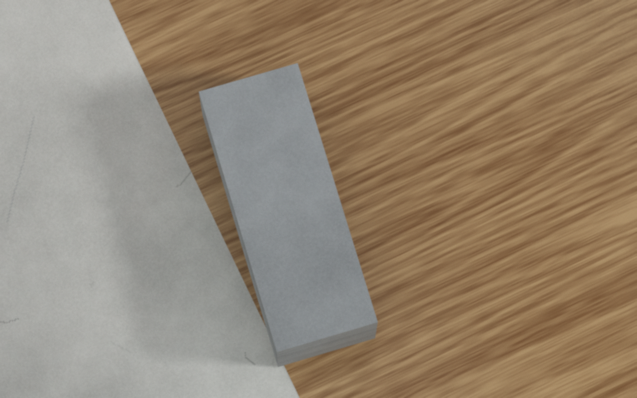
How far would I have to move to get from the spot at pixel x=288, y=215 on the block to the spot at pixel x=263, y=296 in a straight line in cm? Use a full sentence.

The vector from the spot at pixel x=288, y=215 on the block to the spot at pixel x=263, y=296 has a length of 3.2 centimeters.

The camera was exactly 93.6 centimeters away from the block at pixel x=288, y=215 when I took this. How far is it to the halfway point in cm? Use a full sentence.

Going by the figure you gave, it's 46.8 centimeters.

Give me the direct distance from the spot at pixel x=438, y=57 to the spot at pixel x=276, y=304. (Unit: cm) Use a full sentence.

Taking depth into account, the spot at pixel x=438, y=57 and the spot at pixel x=276, y=304 are 12.7 centimeters apart.

